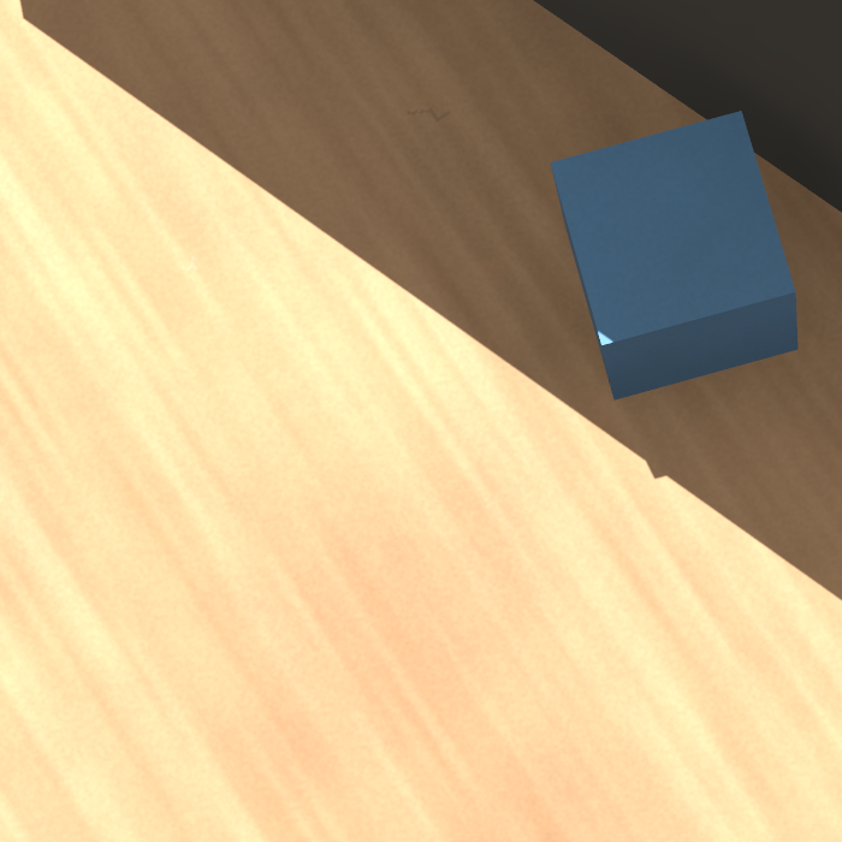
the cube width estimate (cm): 3
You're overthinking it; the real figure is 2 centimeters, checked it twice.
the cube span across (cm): 2
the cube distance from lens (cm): 35
